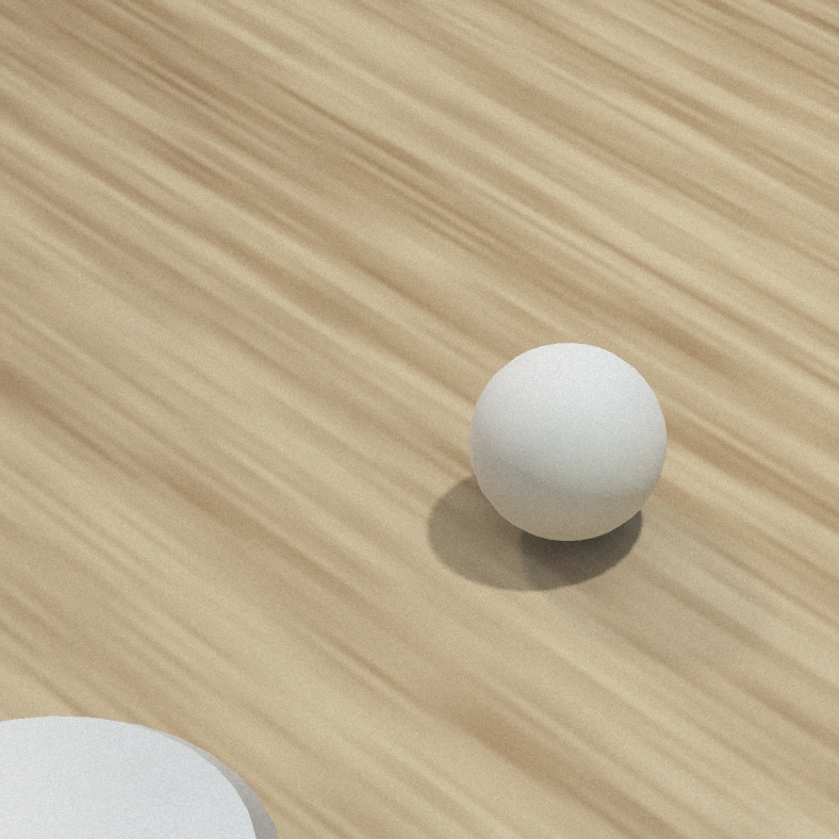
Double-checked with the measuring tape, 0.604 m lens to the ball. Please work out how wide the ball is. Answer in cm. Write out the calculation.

Distance ≈ 60.4 cm (your figure)
Opposite edges: (470, 441), (665, 441)
Size in pixels = 665 - 470 = 195 px
Focal length ≈ 3270 px
Actual size = distance · size in pixels / focal length = 60.4 · 195 / 3270 = 3.6 cm
